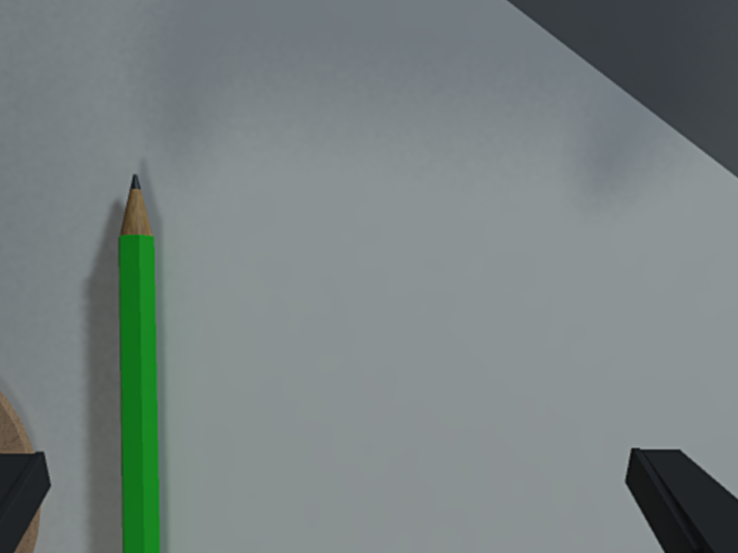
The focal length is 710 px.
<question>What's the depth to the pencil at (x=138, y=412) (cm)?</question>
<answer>18.6 centimetres</answer>
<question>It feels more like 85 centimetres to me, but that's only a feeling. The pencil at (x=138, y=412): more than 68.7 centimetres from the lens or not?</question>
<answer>no</answer>
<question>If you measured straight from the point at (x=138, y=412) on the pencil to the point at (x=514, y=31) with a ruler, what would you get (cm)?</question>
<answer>14.7 centimetres</answer>
